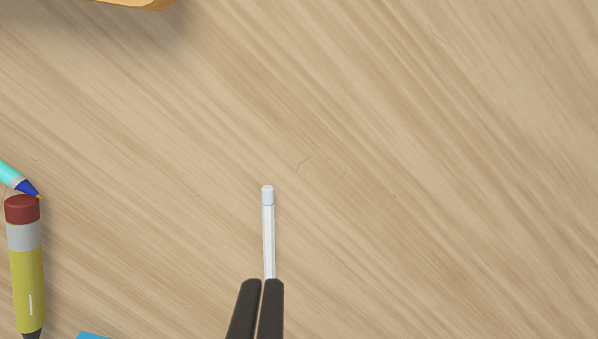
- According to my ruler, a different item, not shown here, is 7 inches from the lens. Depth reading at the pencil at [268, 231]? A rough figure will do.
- About 7 inches.
